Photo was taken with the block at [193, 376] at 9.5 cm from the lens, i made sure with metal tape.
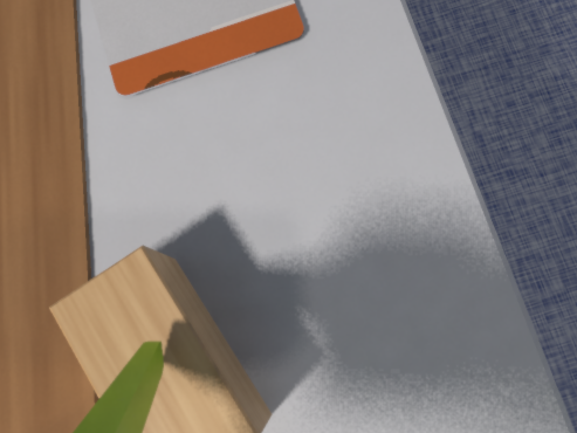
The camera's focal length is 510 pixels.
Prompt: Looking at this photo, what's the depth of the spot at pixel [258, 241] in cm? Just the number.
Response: 12.4

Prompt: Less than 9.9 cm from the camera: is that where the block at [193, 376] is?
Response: Yep

